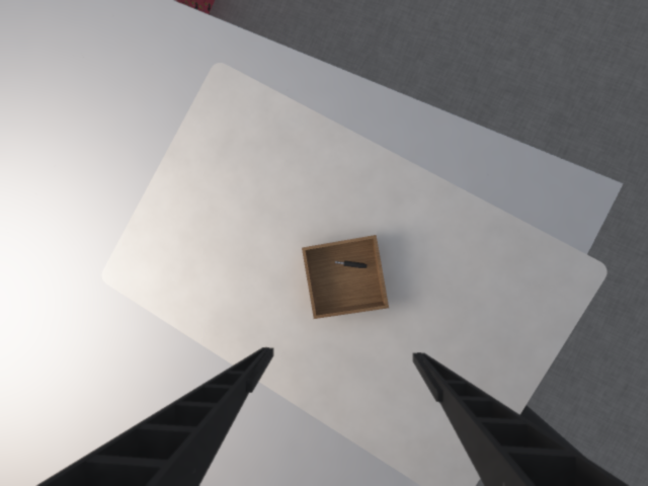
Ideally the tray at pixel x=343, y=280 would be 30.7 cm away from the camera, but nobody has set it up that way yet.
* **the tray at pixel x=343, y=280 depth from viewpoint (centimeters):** 35.8
